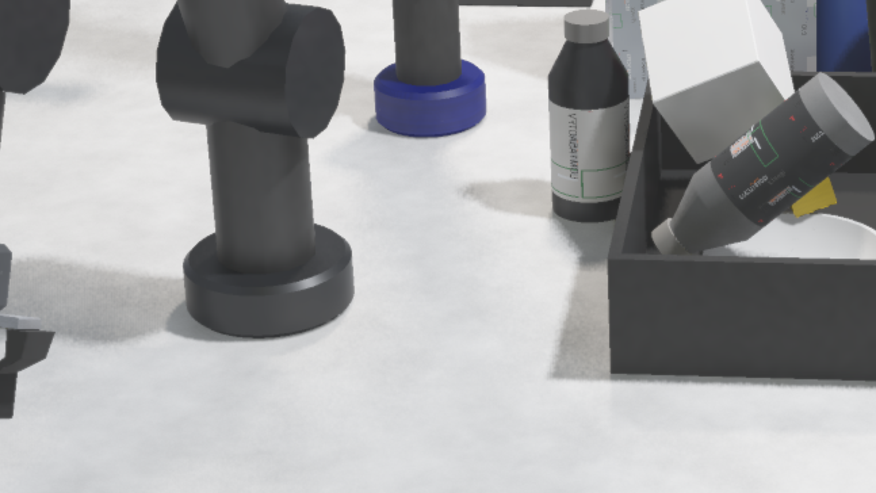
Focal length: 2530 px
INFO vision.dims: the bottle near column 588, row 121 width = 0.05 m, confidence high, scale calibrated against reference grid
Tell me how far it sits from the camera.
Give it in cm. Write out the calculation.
Real size = 5.0 cm (given)
Endpoints: (548, 117), (628, 115)
Size in the image = √((628 − 548)² + (117 − 115)²) = 80 px
Distance from the camera = focal length × real size / size in the image = 2530 × 5.0 / 80 = 158.1 cm
